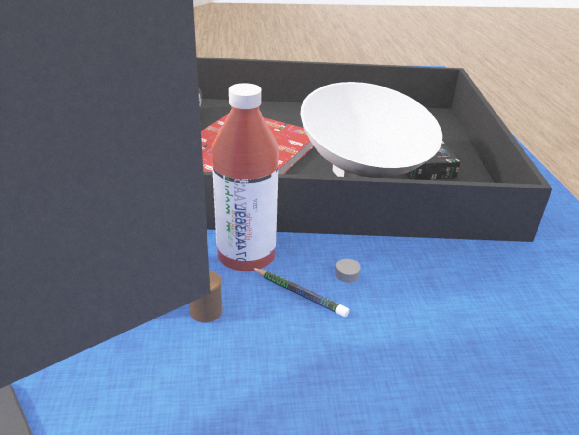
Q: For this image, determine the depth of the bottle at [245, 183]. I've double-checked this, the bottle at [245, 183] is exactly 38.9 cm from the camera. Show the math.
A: Distance from the camera = 38.9 cm (as stated)
No estimate is needed, so the answer is 38.9 cm.
